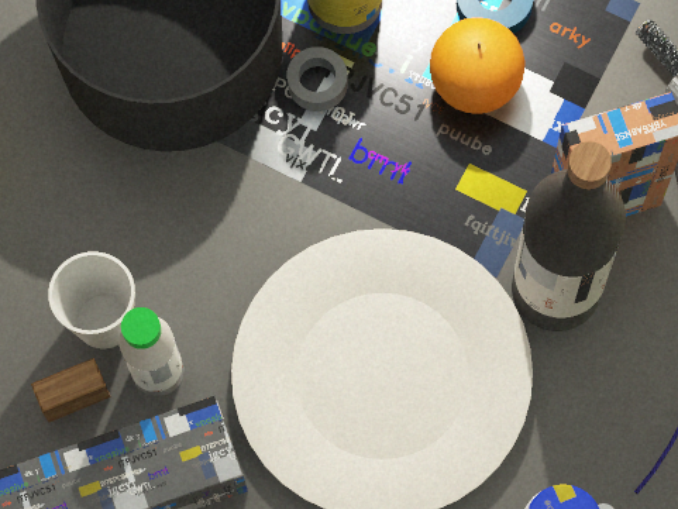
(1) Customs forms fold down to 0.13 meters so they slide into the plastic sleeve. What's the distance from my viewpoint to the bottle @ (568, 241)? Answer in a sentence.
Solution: Relative to the camera, the bottle @ (568, 241) sits at a depth of 1.57 meters.
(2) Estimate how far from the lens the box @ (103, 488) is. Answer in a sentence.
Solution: Along the camera's viewing axis, the box @ (103, 488) is 1.67 meters out.
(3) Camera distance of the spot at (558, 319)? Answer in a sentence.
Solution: The spot at (558, 319) has a depth from the camera of 1.73 meters.
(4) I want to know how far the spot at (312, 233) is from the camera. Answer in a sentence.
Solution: The distance from the camera to the spot at (312, 233) is 1.8 meters.
